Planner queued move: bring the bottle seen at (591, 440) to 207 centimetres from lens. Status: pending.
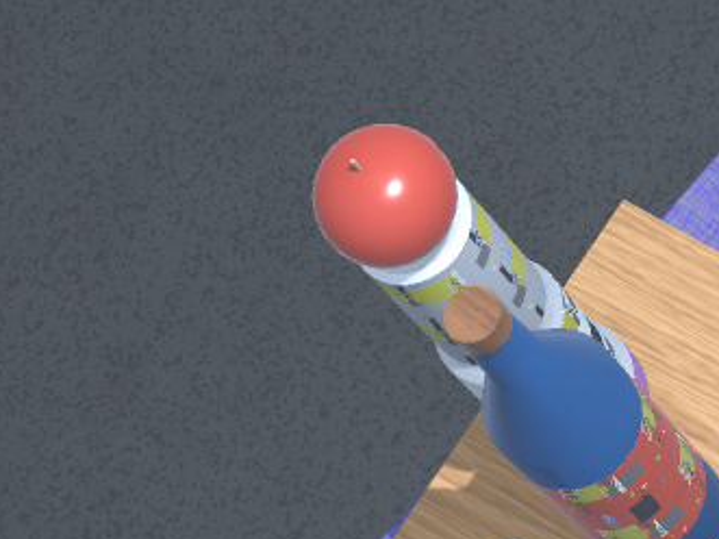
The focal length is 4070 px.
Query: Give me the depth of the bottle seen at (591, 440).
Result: 206 centimetres from the camera.
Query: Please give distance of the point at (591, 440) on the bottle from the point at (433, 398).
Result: It's about 105 centimetres.
